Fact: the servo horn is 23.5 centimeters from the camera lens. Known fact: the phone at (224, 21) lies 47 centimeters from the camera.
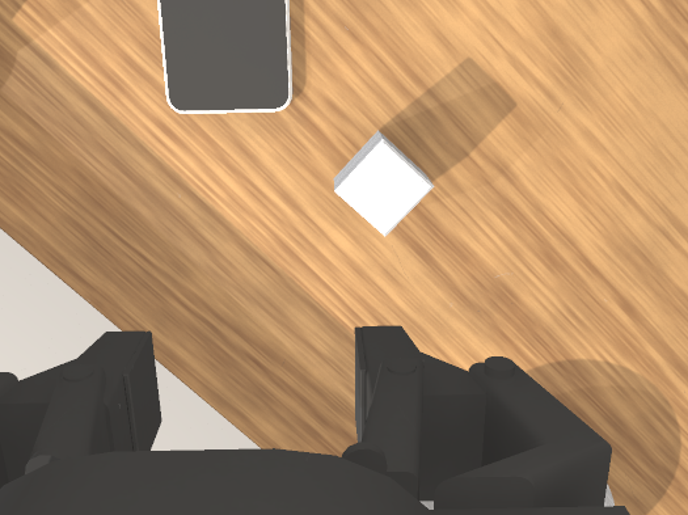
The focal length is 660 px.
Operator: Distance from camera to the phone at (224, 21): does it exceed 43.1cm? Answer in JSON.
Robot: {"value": true}
